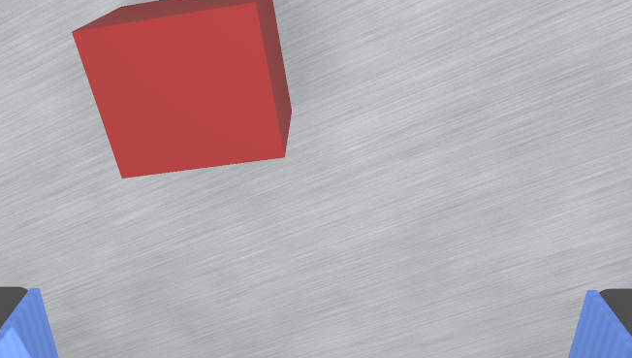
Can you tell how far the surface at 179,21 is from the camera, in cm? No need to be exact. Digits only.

15

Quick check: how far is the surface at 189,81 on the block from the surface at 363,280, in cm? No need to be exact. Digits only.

12

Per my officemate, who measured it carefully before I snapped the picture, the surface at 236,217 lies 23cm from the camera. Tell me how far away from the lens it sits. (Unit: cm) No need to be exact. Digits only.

23

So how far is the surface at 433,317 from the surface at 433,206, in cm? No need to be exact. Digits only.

6

